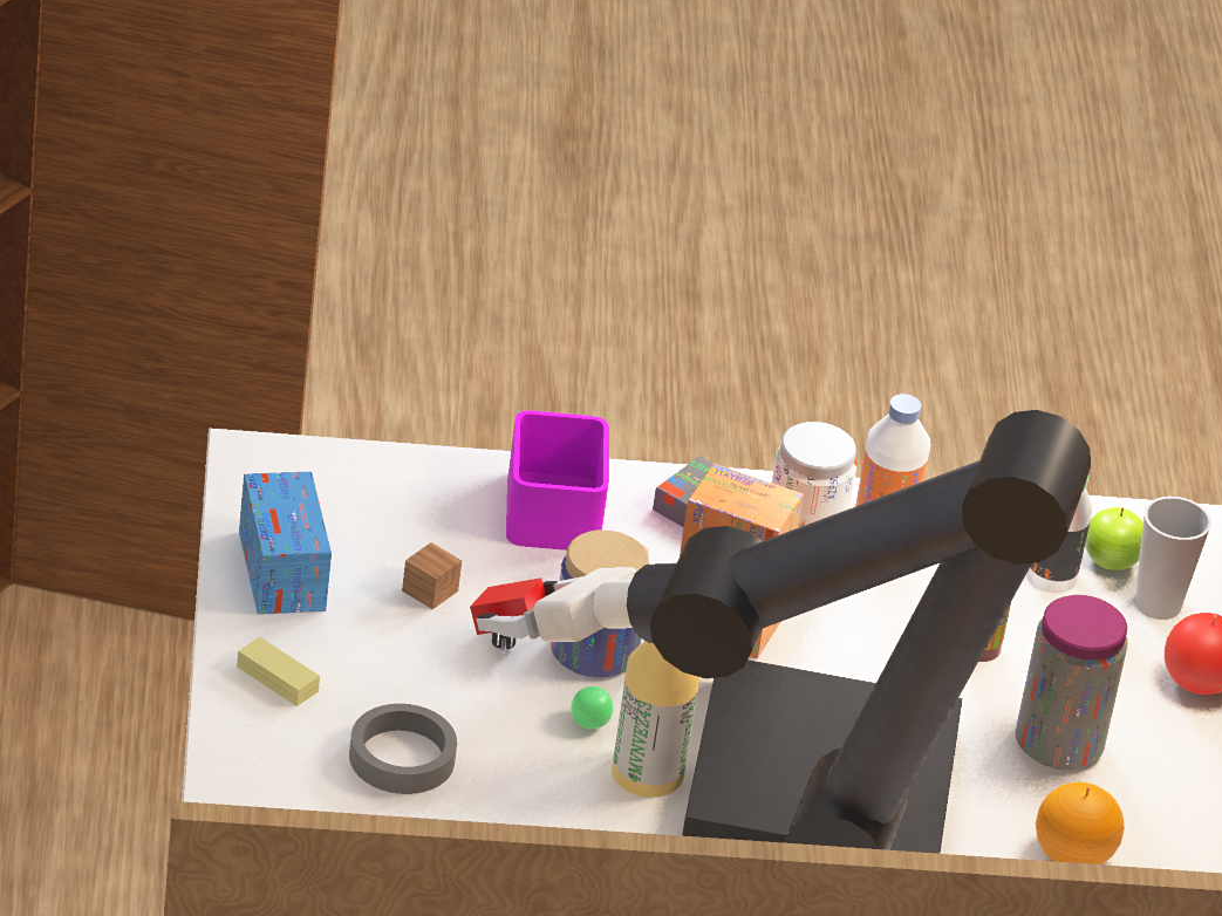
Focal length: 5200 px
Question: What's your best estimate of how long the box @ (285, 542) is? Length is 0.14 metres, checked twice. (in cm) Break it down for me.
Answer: Physical size ≈ 14.0 cm (as stated)
Answer: 14.0 cm
